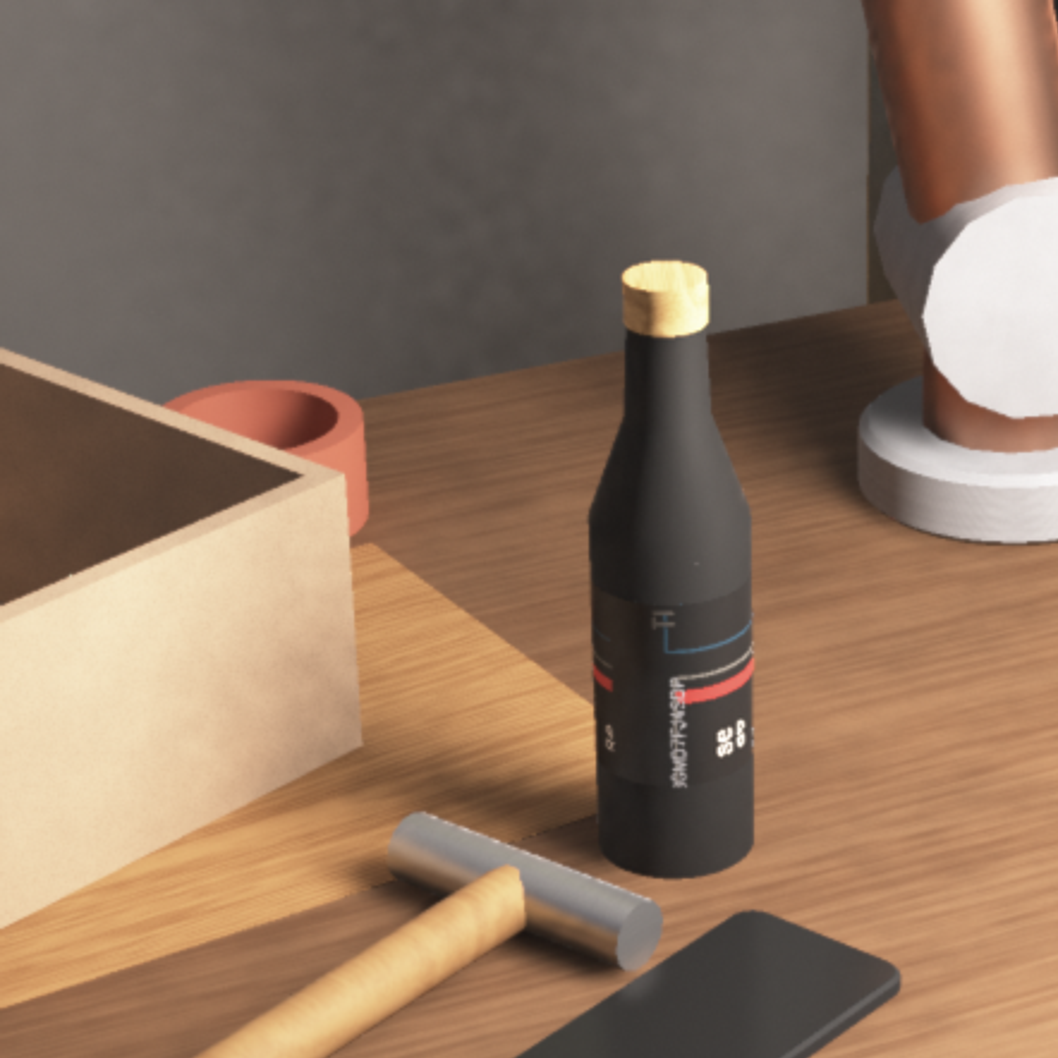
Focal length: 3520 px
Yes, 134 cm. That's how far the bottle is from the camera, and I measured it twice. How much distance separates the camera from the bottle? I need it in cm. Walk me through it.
Distance ≈ 134.0 cm (from the question)
No estimate is needed, so the answer is 134.0 cm.
